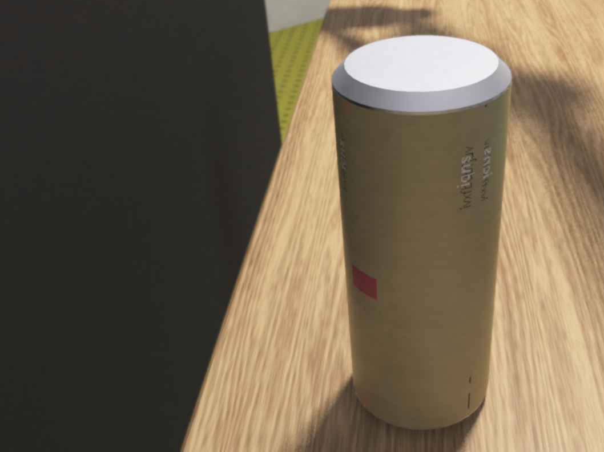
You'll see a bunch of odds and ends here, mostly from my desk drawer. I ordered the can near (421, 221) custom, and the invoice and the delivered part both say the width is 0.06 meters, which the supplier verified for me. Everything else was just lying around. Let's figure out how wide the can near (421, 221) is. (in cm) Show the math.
Actual size = 6.0 cm (your figure)
No estimate is needed, so the answer is 6.0 cm.
